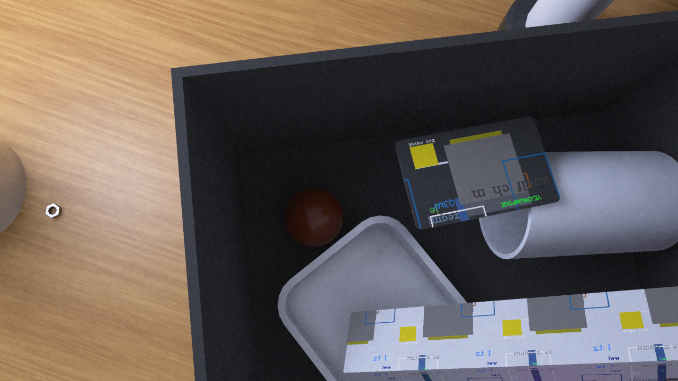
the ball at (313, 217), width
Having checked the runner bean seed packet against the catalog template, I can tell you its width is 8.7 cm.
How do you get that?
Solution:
Distance ≈ 40.8 cm
Endpoints: (284, 217), (342, 217)
Span in the image = 342 - 284 = 58 px
Focal length ≈ 580 px
Actual span = distance * span in the image / focal length = 40.8 * 58 / 580 = 4.1 cm
